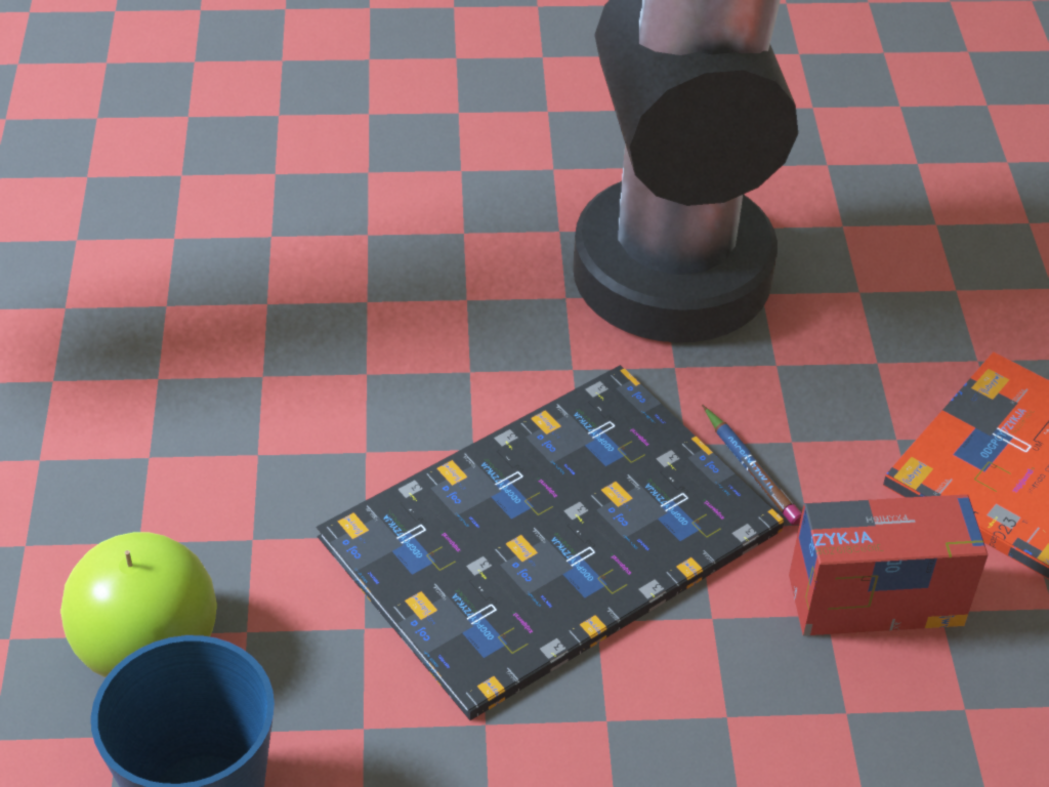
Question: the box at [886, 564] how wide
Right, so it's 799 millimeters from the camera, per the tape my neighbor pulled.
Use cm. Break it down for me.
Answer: Depth = 79.9 cm (from the question)
Opposite edges: (884, 499), (892, 629)
Apparent span = √((892 − 884)² + (629 − 499)²) = 130 px
Focal length ≈ 1830 px
True span = depth × apparent span / focal length = 79.9 × 130 / 1830 = 5.7 cm
